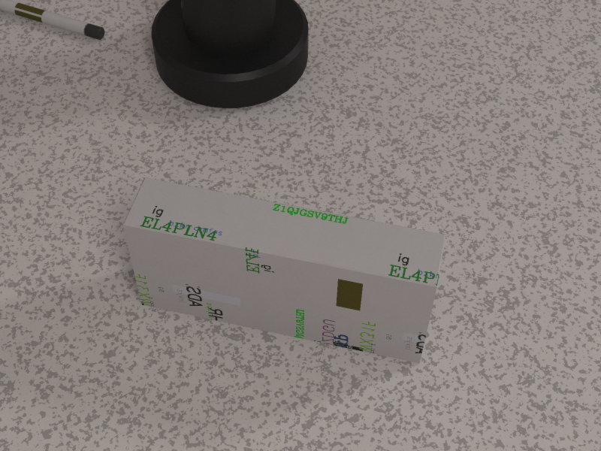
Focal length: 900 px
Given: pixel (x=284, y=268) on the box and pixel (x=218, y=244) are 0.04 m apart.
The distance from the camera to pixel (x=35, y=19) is 0.751 m.
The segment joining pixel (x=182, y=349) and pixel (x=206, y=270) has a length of 0.063 m.
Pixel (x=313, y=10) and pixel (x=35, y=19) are 0.234 m apart.
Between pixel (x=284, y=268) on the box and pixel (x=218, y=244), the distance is 0.04 m.
